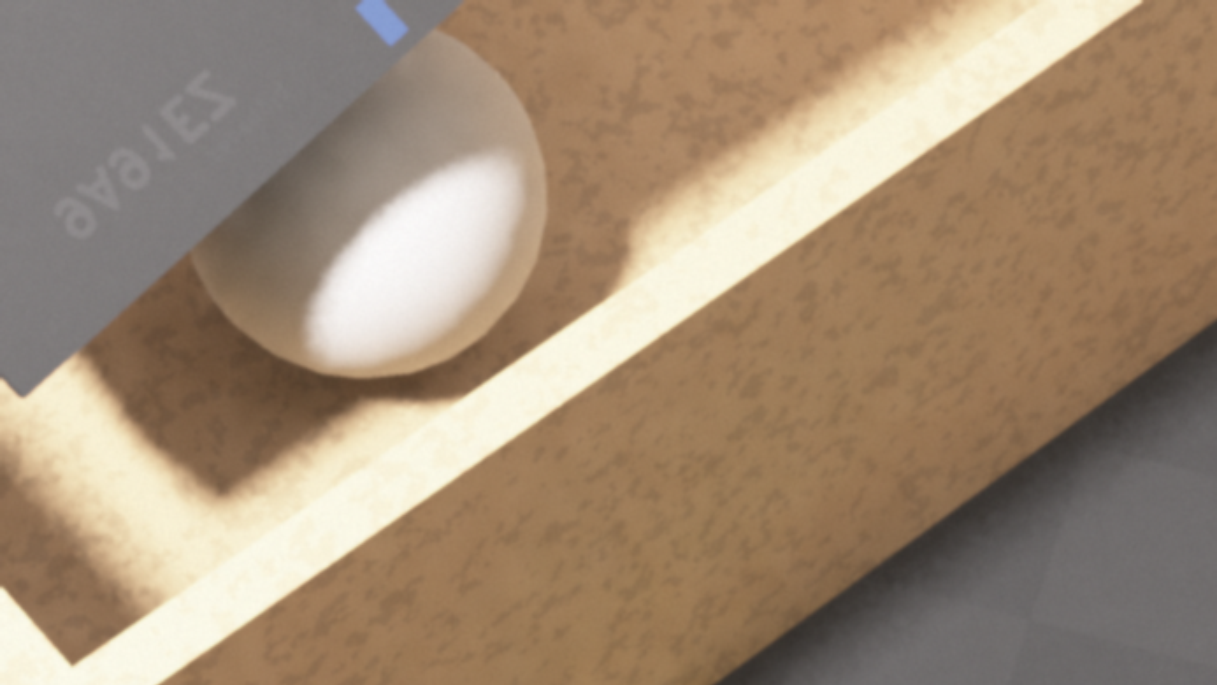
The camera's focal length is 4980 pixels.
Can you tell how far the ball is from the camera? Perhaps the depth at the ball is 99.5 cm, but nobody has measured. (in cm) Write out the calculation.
Real size: about 6.3 cm
Endpoints: (272, 350), (527, 119)
Size in pixels = sqrt((527 - 272)^2 + (350 - 119)^2) = 344 px
Distance = focal length * real size / size in pixels = 4980 * 6.3 / 344 = 91.2 cm
